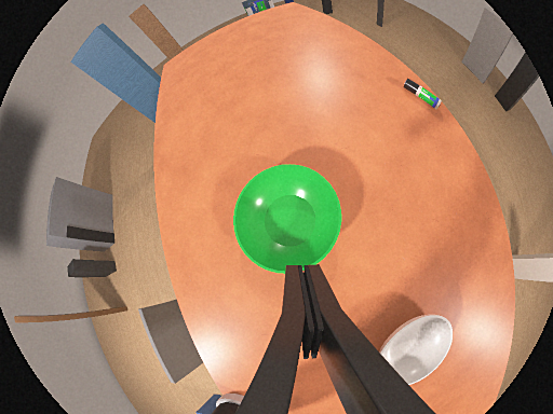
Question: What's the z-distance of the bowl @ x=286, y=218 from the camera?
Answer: 22.5 cm

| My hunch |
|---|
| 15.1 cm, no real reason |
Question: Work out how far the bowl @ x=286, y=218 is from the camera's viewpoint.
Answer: 22.5 cm

